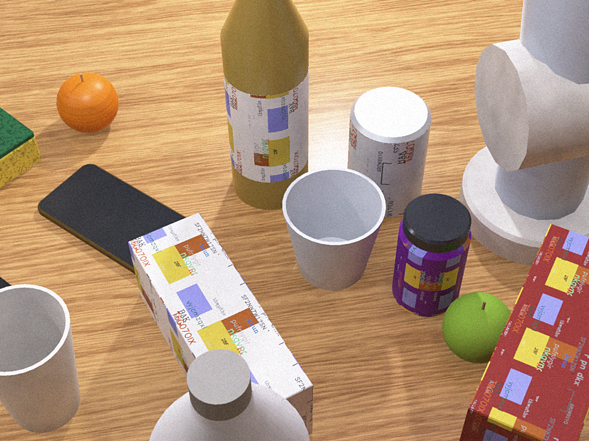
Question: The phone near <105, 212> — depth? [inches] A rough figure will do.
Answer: About 36 in.

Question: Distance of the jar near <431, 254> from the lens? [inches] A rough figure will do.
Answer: Estimated at 30 in.

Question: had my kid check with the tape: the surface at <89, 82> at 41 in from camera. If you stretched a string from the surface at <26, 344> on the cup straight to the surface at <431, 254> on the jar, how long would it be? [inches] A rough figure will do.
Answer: I get 15 in.

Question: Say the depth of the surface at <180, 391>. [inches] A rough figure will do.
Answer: 34 in.

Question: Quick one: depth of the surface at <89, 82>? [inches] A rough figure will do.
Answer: The stated value is 41 in.

